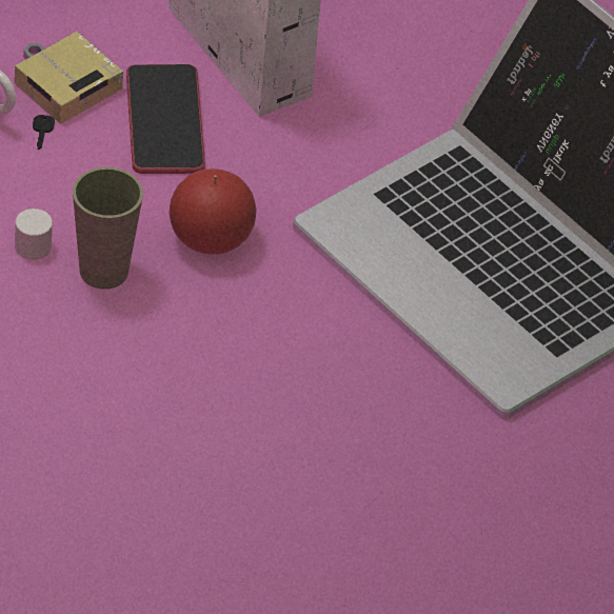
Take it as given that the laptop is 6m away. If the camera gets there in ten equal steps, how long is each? 0.6m
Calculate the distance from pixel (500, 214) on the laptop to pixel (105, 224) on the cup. approximately 0.5m
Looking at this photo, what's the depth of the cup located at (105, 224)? approximately 5.8m
